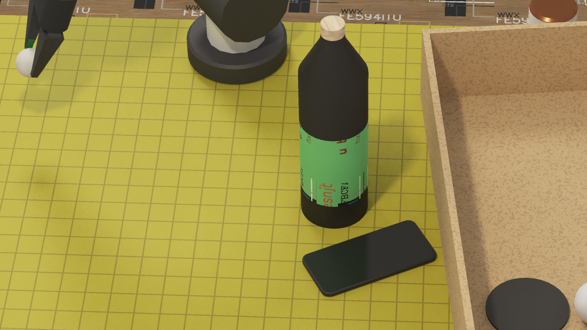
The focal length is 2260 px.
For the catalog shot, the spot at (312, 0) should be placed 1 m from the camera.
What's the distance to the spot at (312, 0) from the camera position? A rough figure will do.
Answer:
Approximately 4.6 m
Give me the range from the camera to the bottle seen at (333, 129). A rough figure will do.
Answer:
Approximately 2.8 m
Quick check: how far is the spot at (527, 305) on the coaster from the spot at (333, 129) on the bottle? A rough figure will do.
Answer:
Approximately 0.3 m
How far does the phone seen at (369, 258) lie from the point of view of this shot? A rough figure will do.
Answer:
Approximately 2.9 m
